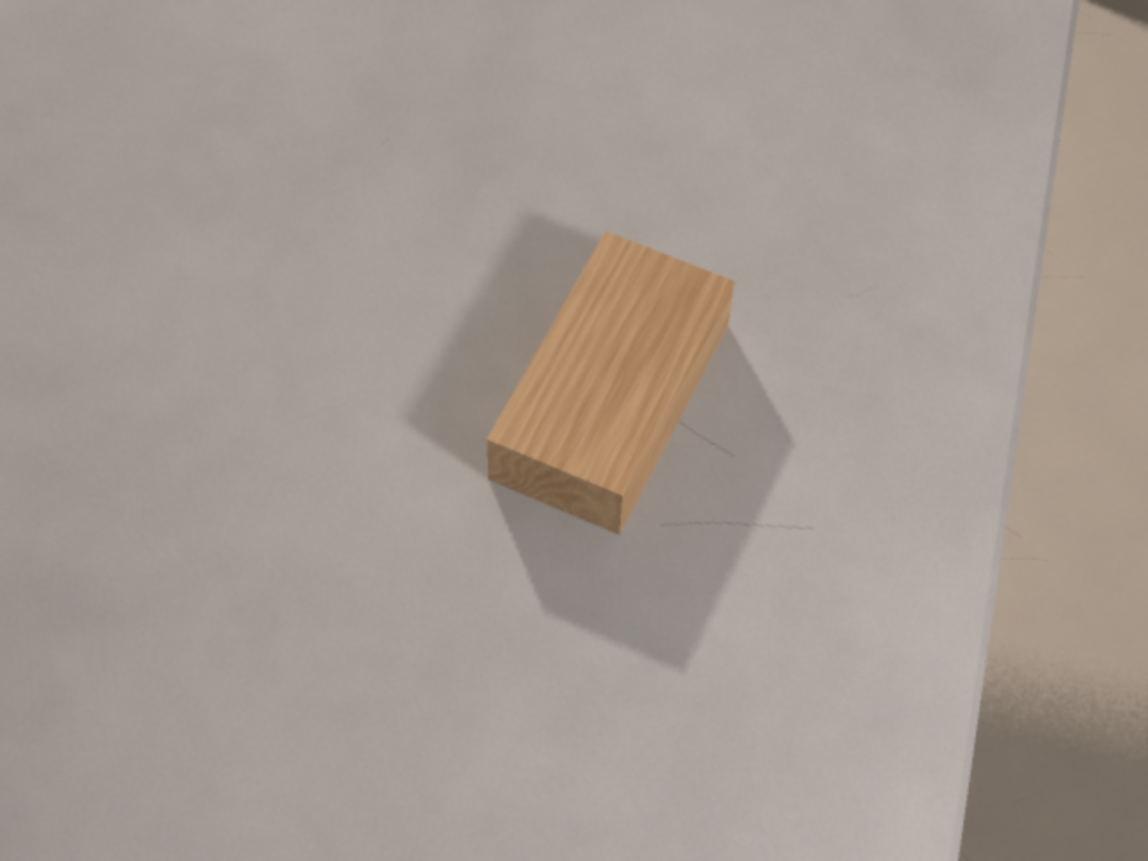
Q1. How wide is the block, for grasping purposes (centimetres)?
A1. 3.7 centimetres.

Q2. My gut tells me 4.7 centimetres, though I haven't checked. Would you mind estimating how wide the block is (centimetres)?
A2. 3.7 centimetres.

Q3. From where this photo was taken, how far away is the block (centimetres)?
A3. 51.2 centimetres.

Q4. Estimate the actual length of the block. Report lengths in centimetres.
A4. 6.9 centimetres.

